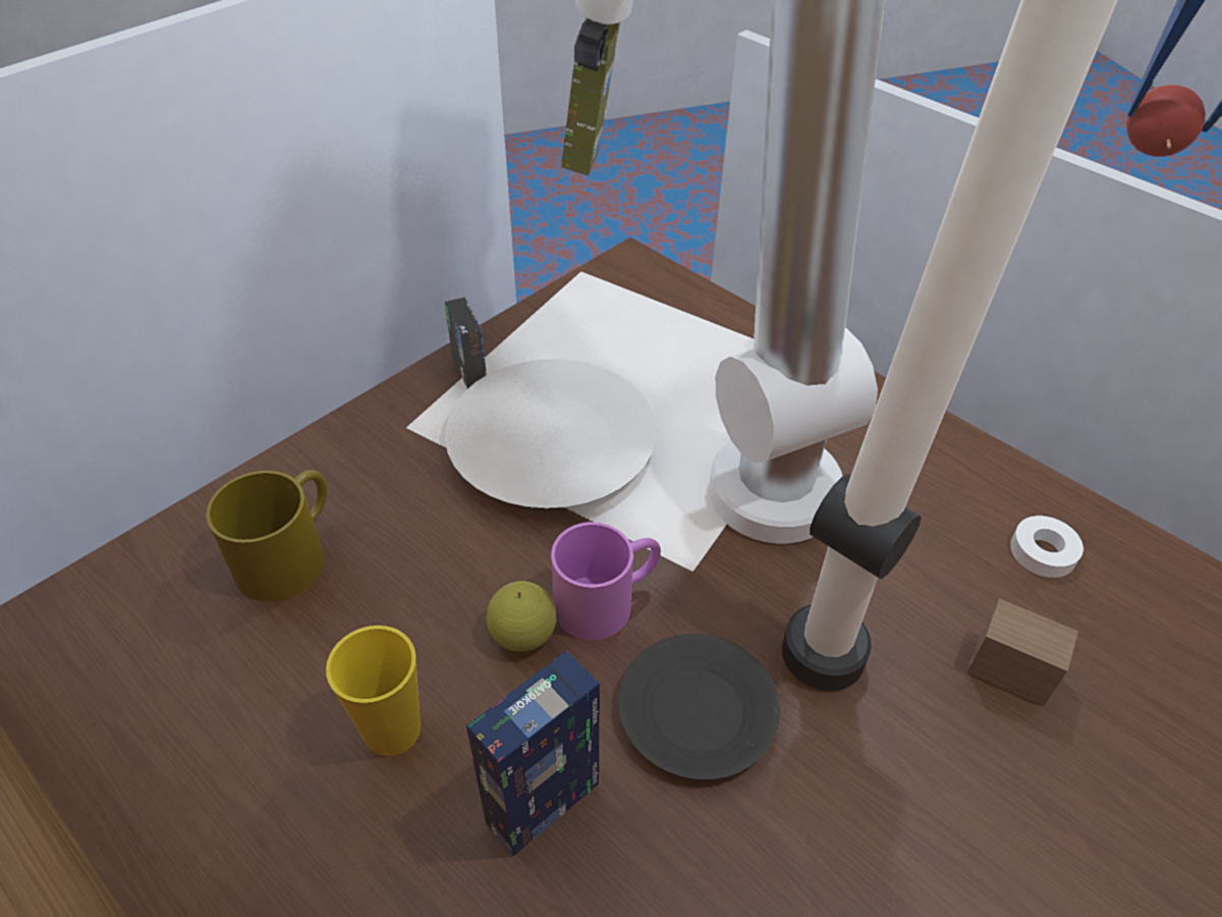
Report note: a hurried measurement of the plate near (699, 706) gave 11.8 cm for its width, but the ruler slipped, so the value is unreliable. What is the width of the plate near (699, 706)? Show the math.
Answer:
Distance from the camera ~ 85.0 cm
Opposite edges: (618, 706), (779, 706)
Apparent size = 779 - 618 = 161 px
Focal length ~ 950 px
Physical size = distance from the camera * apparent size / focal length = 85.0 * 161 / 950 = 14.4 cm
